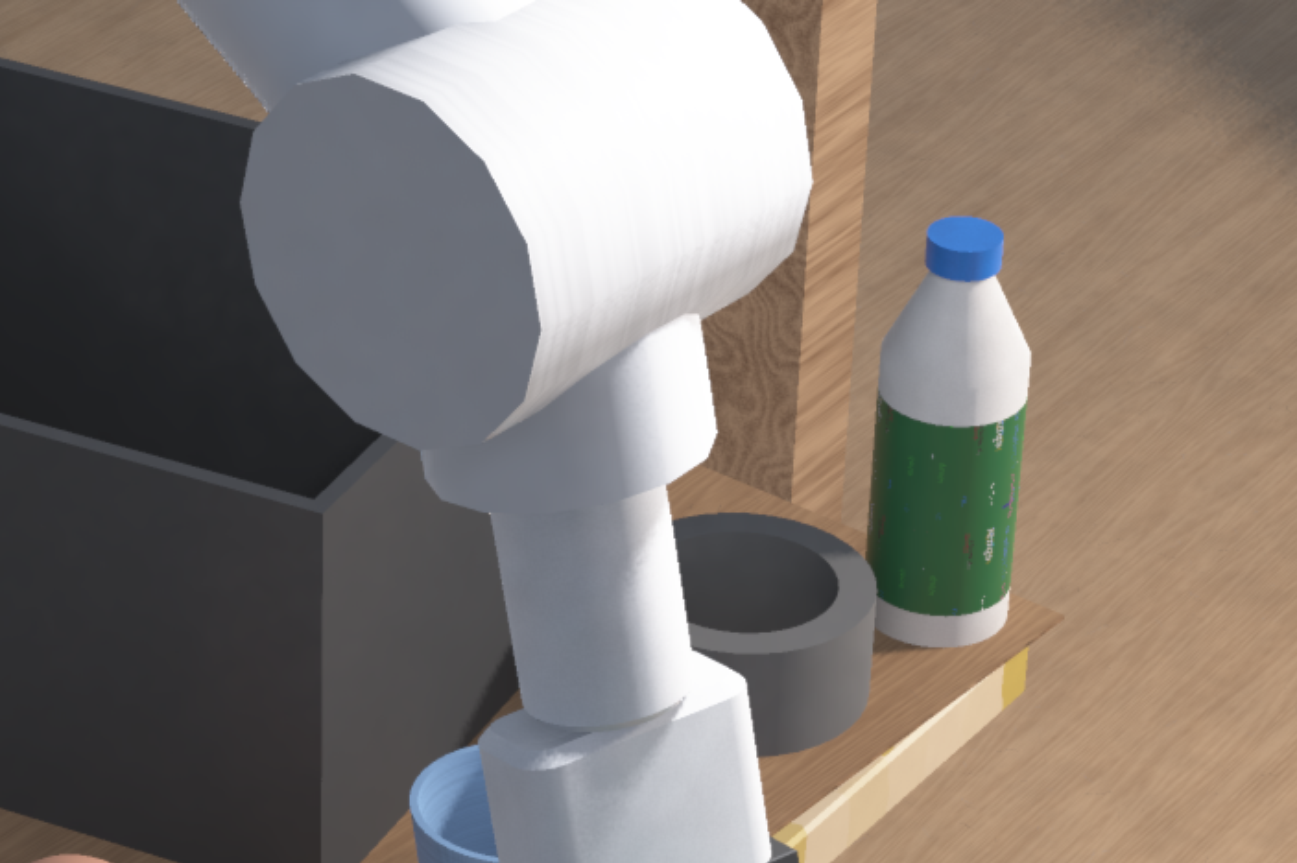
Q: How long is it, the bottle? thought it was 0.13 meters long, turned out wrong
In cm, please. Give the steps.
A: Depth ≈ 201.3 cm
Edge pixels: (933, 646), (966, 216)
Span in pixels = √((966 - 933)² + (646 - 216)²) = 431 px
Focal length ≈ 5070 px
True span = depth · span in pixels / focal length = 201.3 · 431 / 5070 = 17.1 cm
